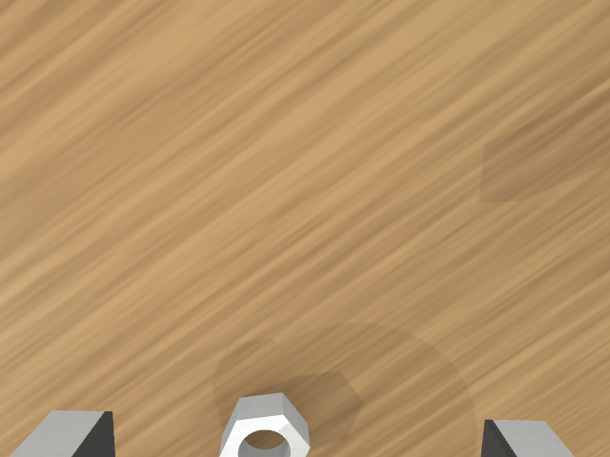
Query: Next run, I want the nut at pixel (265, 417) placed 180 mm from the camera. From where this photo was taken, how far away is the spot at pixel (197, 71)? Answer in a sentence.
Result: The spot at pixel (197, 71) sits 141 mm from the camera.
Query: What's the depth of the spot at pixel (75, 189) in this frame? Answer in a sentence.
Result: Relative to the camera, the spot at pixel (75, 189) sits at a depth of 145 mm.
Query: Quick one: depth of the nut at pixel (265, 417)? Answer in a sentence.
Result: The distance from the camera to the nut at pixel (265, 417) is 148 mm.
